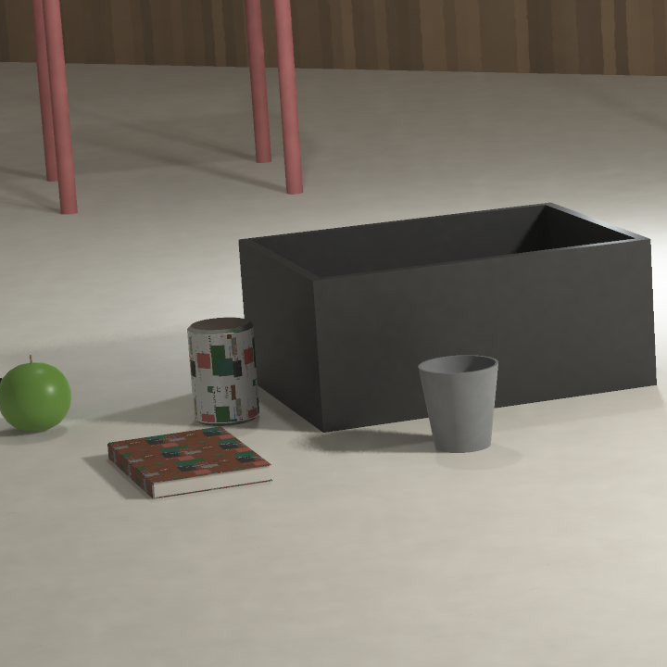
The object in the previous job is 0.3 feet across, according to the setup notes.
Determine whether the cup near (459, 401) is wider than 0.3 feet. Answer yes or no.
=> no
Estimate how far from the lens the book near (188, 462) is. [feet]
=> 9.3 feet
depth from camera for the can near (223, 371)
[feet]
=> 10 feet
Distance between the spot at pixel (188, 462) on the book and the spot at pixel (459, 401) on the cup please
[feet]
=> 1 foot
